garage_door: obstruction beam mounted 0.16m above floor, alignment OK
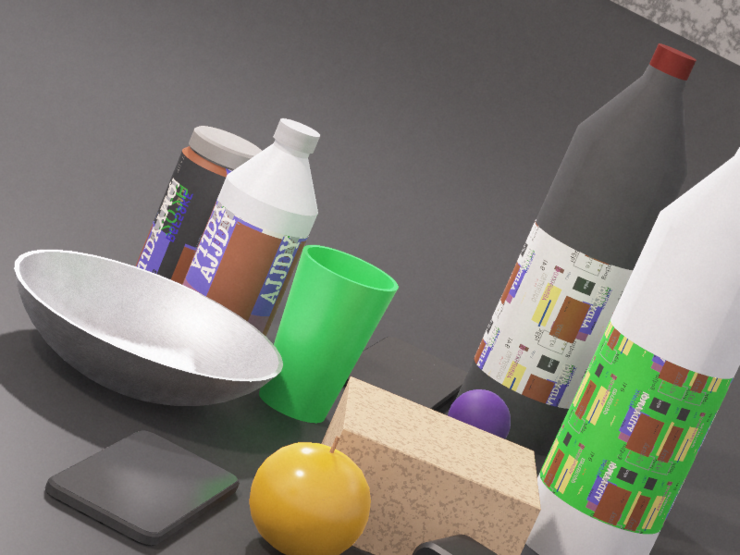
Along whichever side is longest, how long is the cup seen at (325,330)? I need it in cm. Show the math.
Depth ≈ 157.6 cm
Edges: (300, 419), (354, 256)
Size in the image = √((354 - 300)² + (419 - 256)²) = 172 px
Focal length ≈ 2300 px
Real size = depth × size in the image / focal length = 157.6 × 172 / 2300 = 11.8 cm
